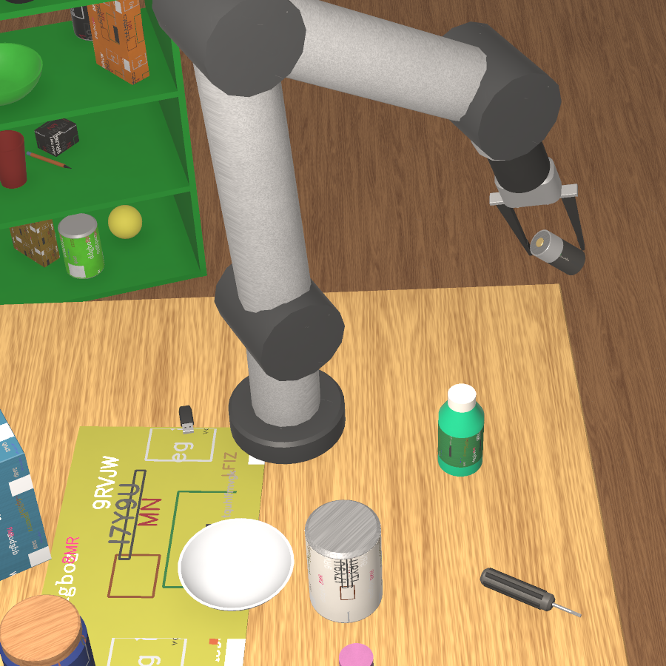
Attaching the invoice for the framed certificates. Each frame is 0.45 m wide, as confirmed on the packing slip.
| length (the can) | 0.13 m |
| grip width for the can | 0.07 m |
